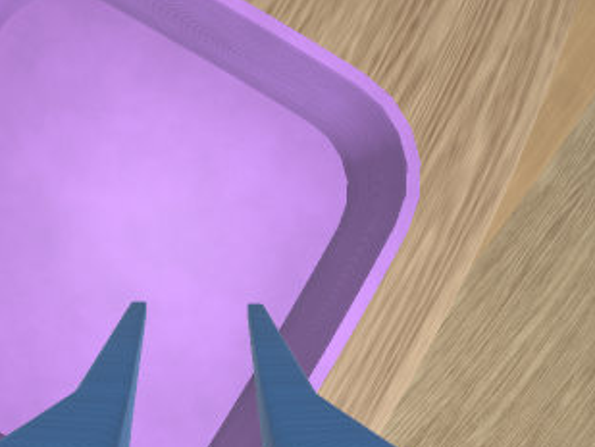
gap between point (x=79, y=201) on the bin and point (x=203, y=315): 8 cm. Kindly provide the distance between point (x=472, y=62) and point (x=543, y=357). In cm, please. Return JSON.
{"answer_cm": 114}
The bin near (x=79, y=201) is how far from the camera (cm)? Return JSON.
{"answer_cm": 27}
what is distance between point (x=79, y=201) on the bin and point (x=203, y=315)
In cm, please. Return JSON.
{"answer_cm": 8}
